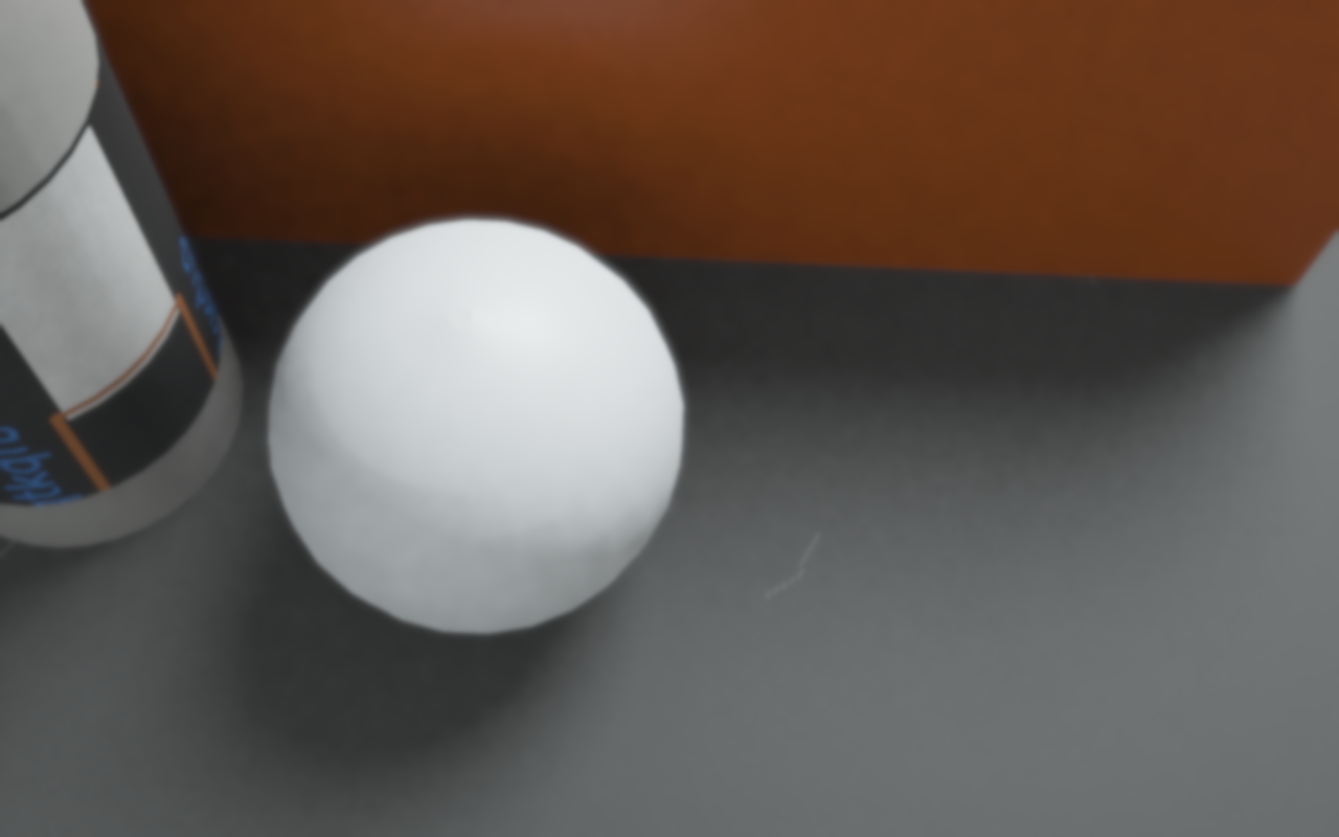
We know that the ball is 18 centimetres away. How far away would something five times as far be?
90 centimetres
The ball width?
5.5 centimetres
